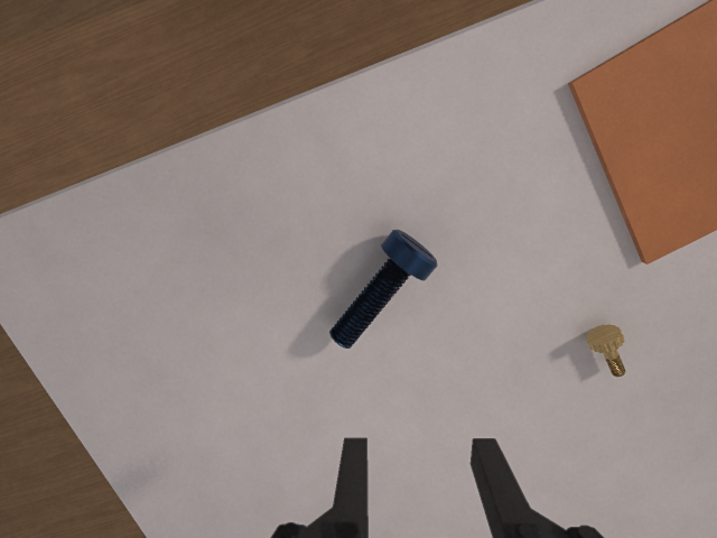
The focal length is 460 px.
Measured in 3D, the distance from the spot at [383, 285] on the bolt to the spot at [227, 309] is 3.8 inches.
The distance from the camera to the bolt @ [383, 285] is 9.6 inches.
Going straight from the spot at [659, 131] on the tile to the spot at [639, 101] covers 0.8 inches.
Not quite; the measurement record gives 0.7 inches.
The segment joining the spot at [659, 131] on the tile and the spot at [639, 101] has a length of 0.7 inches.
